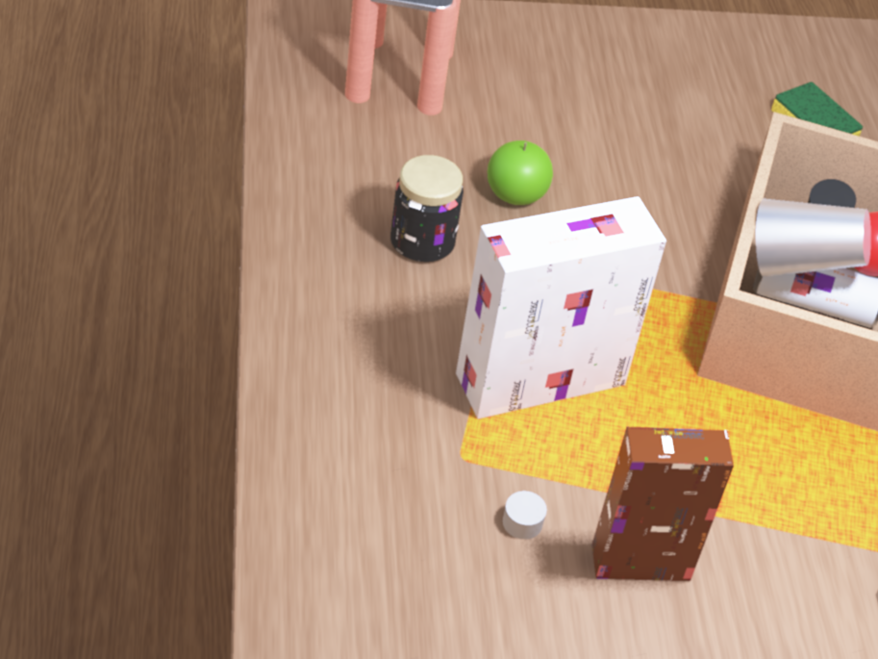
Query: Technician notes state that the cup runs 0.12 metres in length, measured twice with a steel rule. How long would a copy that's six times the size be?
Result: It works out to 0.72 metres.
